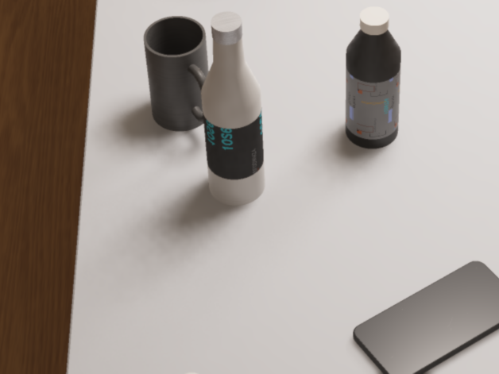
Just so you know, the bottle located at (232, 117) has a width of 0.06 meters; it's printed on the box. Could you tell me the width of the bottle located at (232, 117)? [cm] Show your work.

Physical size ≈ 6.0 cm (as stated)
No estimate is needed, so the answer is 6.0 cm.
